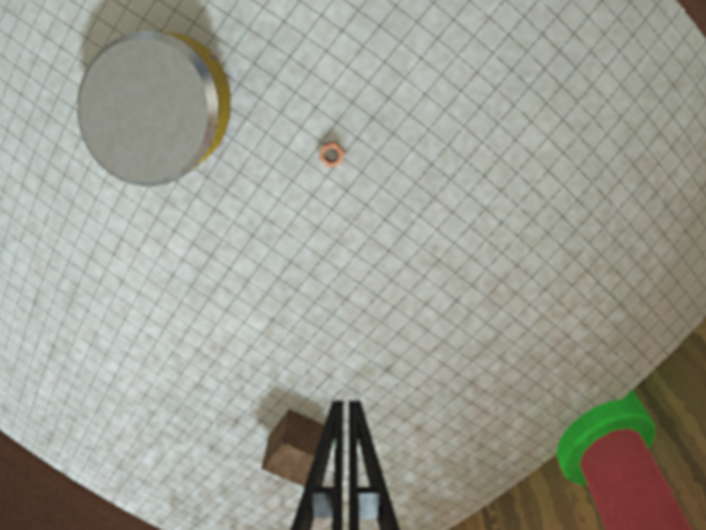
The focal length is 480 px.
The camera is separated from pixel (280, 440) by 323 millimeters.
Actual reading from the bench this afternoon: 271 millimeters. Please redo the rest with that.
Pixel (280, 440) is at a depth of 271 millimeters.
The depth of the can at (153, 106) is 185 millimeters.
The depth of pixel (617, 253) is 242 millimeters.
